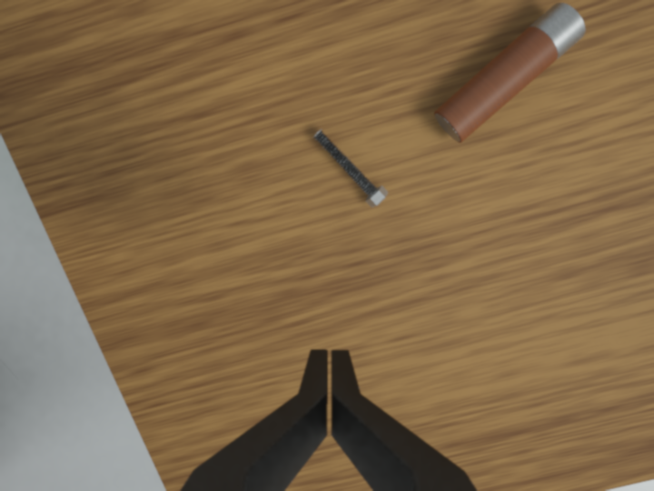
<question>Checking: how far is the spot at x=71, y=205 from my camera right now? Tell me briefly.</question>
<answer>The camera is 210 mm from the spot at x=71, y=205.</answer>
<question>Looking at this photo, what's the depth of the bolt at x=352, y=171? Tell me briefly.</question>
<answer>The camera is 200 mm from the bolt at x=352, y=171.</answer>
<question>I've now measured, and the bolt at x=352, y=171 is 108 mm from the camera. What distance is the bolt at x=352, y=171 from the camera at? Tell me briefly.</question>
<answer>That's 108 mm.</answer>
